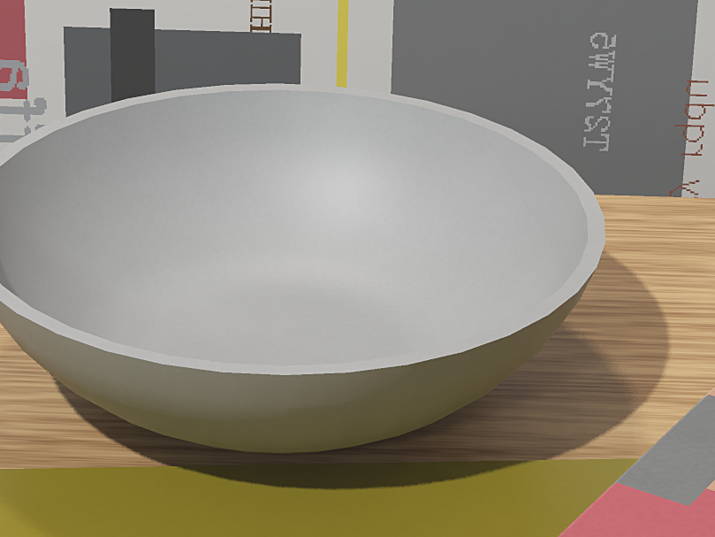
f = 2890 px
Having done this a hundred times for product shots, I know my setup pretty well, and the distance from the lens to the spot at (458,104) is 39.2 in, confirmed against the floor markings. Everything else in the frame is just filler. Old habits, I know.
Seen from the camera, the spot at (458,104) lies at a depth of 39.2 in.
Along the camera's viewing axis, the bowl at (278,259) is 24.8 in out.
